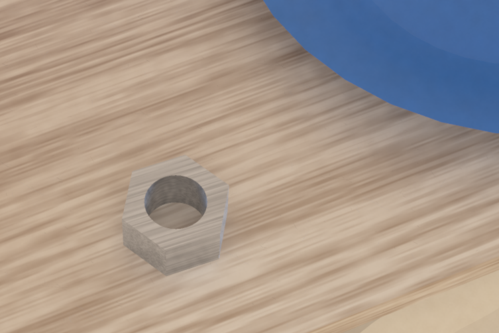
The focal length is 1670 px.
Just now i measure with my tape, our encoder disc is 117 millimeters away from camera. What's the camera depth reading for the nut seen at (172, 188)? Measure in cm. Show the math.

Real size ≈ 3.3 cm
Edge pixels: (125, 206), (224, 224)
Size in pixels = sqrt((224 - 125)^2 + (224 - 206)^2) = 101 px
Depth = focal length * real size / size in pixels = 1670 * 3.3 / 101 = 54.6 cm
